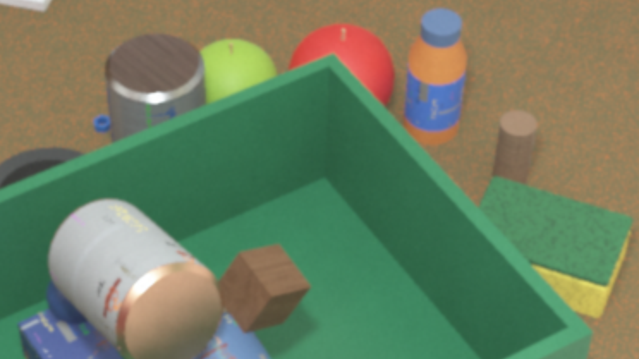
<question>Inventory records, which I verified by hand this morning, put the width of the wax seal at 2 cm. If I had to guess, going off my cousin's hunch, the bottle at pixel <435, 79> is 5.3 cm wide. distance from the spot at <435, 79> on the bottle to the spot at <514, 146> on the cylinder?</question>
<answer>Approximately 7.9 cm</answer>
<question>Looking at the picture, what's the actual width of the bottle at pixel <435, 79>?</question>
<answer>Approximately 4.2 cm</answer>
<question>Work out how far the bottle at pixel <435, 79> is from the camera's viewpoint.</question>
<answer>Approximately 124.1 cm</answer>
